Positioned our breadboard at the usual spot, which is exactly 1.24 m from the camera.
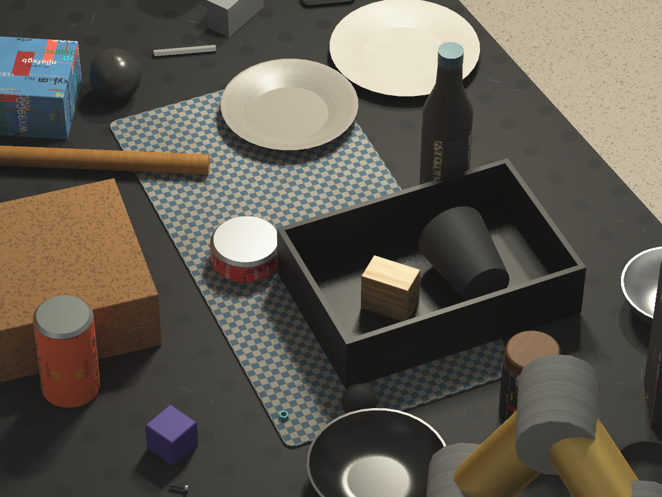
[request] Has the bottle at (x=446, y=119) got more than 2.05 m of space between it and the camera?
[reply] yes
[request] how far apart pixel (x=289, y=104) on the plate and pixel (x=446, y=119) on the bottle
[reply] 0.3 m
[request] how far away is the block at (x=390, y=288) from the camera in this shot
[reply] 2.72 m
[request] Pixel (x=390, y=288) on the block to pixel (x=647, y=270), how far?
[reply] 0.31 m
